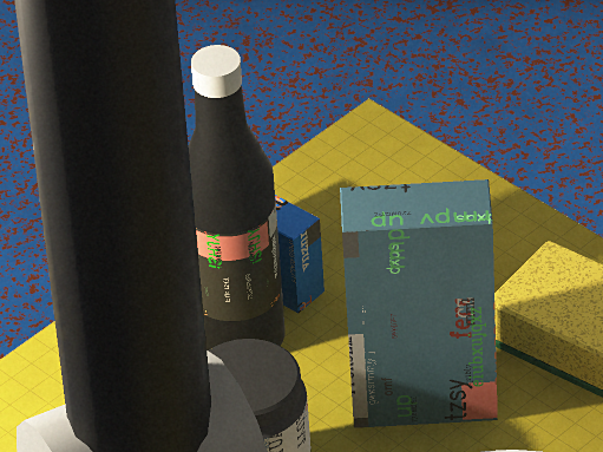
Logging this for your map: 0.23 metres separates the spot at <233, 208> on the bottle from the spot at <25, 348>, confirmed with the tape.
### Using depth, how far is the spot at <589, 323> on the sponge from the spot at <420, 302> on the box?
around 0.15 metres

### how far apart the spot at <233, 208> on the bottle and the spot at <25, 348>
0.23 metres

